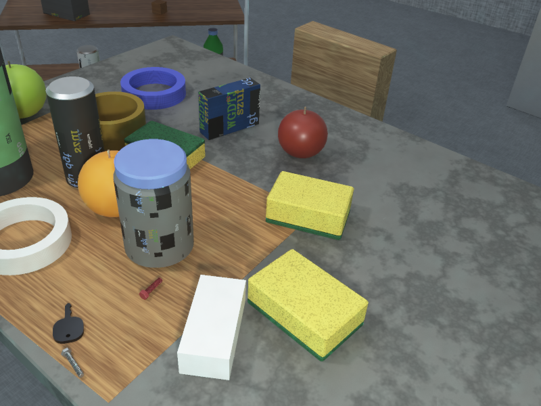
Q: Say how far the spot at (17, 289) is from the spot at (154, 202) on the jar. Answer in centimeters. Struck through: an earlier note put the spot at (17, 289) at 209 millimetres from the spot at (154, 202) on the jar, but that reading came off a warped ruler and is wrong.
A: Straight line: 17.5 cm.
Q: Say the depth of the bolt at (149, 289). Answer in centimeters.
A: I'd estimate 56.7 cm.
